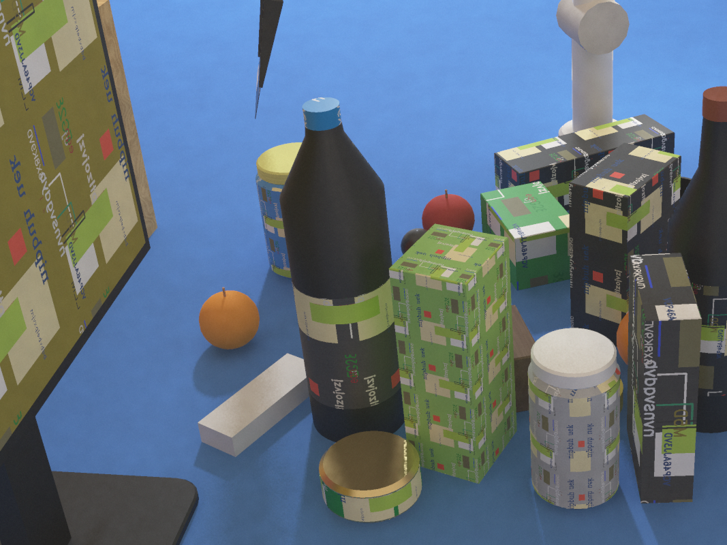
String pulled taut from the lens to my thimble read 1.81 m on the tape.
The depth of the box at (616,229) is 1.1 m.
